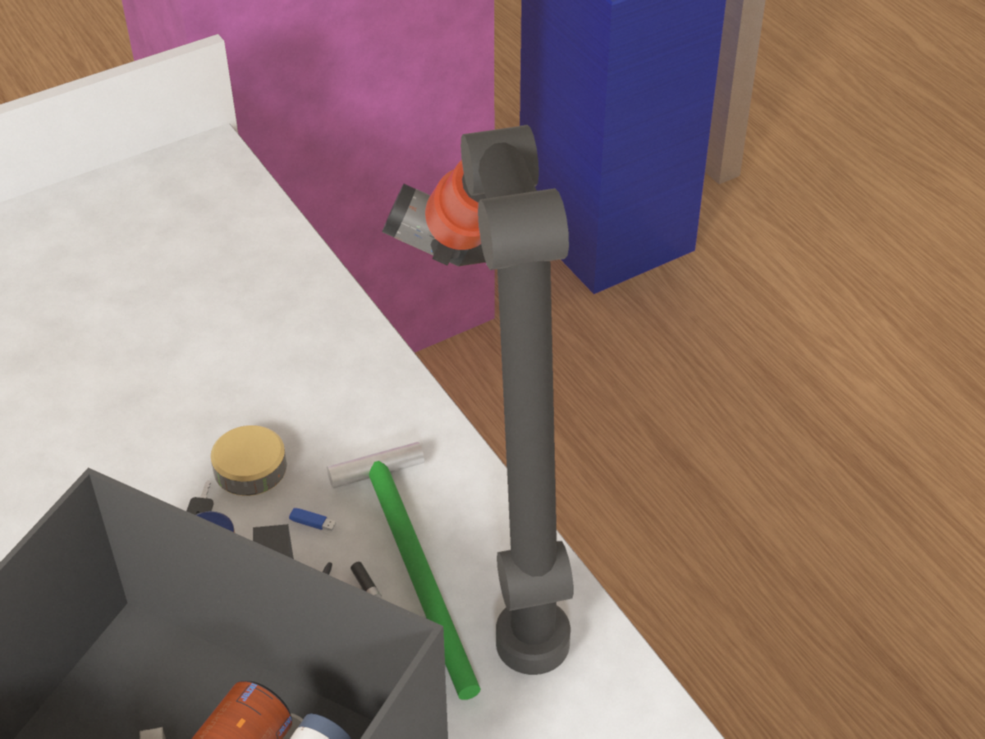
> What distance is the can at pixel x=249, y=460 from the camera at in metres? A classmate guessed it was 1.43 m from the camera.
~1.76 m
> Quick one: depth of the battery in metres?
~1.67 m
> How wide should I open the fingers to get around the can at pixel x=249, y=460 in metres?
~0.08 m
